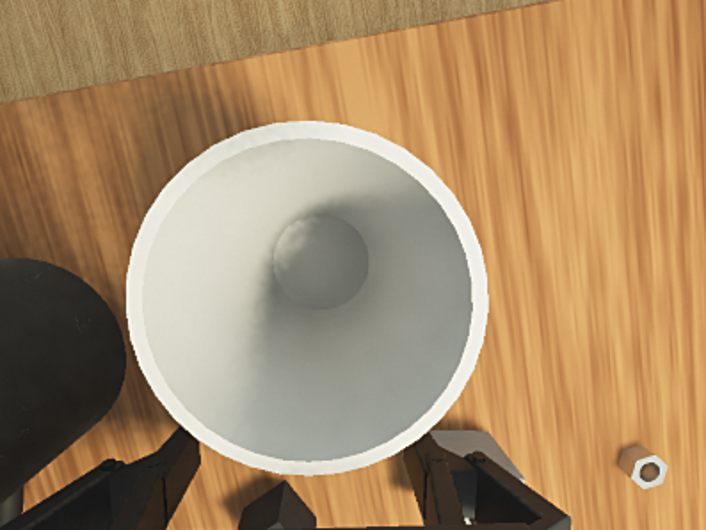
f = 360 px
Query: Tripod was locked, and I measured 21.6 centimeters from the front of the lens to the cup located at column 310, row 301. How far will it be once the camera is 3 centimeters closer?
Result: That would be 18.6 centimeters.
